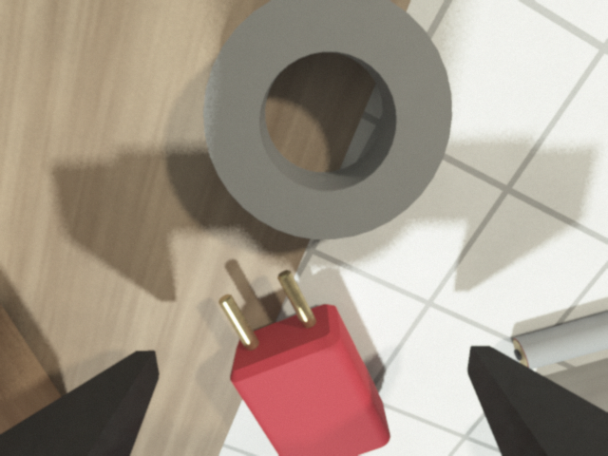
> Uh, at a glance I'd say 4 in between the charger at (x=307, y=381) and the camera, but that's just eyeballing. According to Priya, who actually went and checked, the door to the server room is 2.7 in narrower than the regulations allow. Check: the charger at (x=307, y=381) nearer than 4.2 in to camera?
No.
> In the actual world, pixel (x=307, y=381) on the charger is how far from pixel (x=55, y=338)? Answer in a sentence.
The direct distance between pixel (x=307, y=381) on the charger and pixel (x=55, y=338) works out to 3.4 in.
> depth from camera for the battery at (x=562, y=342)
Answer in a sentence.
The distance from the camera to the battery at (x=562, y=342) is 5.4 in.
